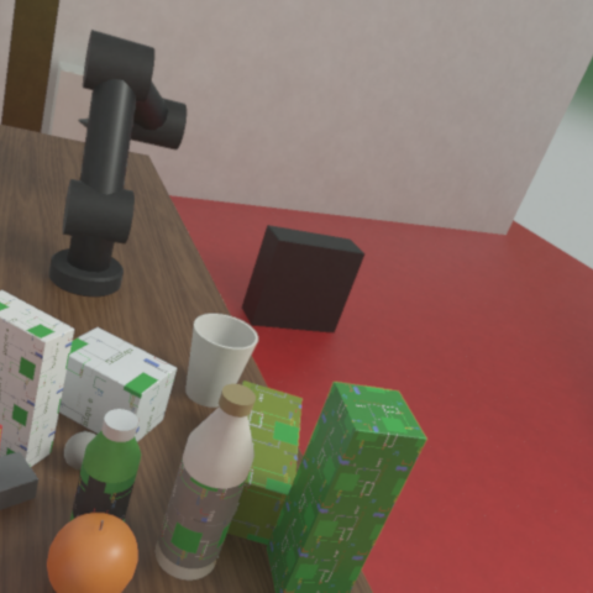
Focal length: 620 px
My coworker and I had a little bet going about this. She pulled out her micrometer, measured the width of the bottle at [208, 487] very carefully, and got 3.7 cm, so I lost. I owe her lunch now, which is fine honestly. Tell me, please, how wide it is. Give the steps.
Actual size = 3.7 cm, as given
So the width is 3.7 cm.
